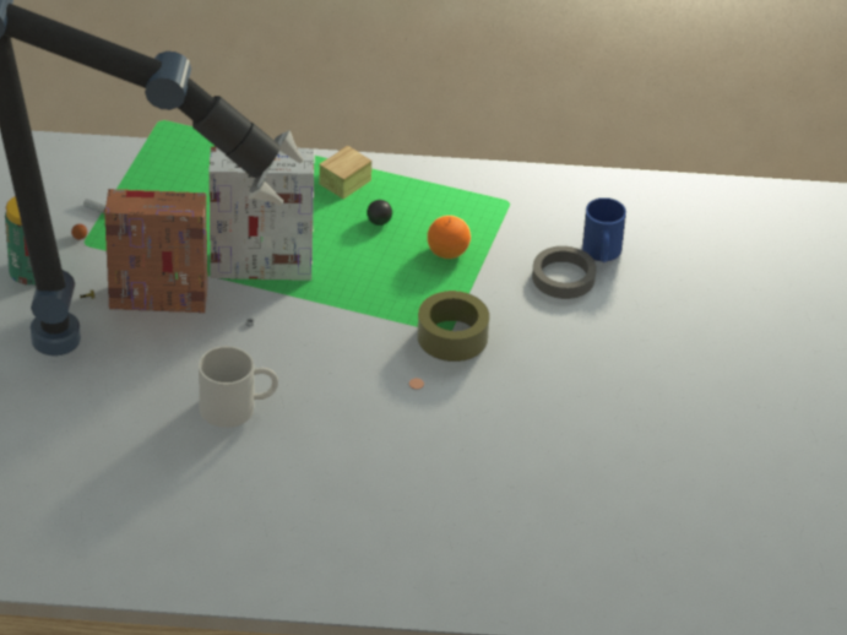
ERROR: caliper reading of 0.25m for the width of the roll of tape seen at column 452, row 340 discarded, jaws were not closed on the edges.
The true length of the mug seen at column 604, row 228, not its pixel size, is 0.1m.
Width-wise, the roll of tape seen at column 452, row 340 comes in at 0.11m.
